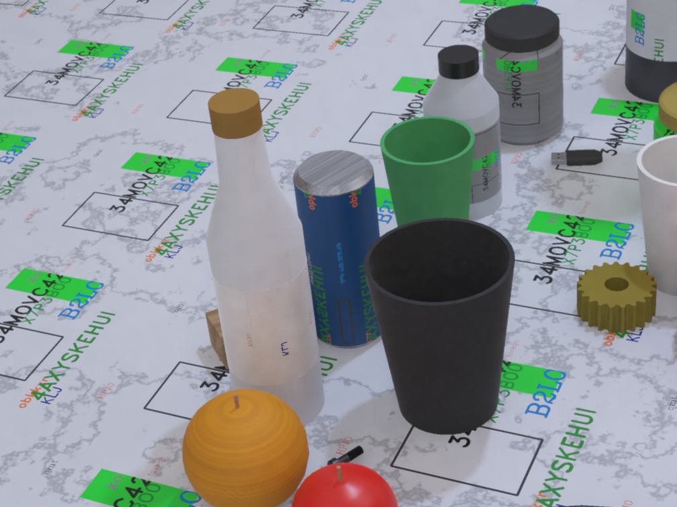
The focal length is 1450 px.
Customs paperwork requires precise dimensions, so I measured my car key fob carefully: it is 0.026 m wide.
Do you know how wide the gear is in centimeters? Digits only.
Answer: 5.2
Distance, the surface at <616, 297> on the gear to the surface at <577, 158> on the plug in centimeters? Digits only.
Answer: 20.4
